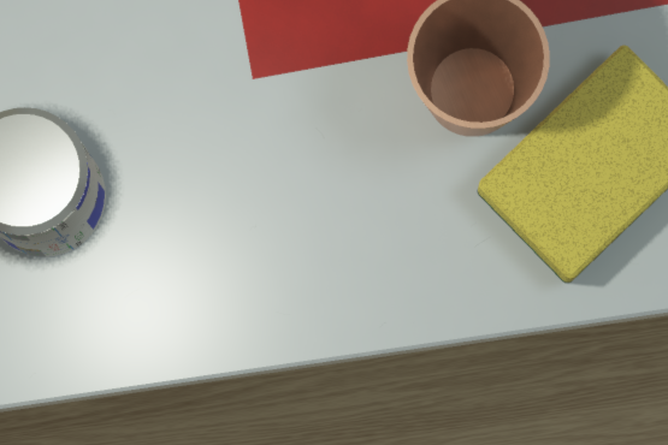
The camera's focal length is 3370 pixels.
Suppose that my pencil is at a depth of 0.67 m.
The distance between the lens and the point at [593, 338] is 2.4 m.
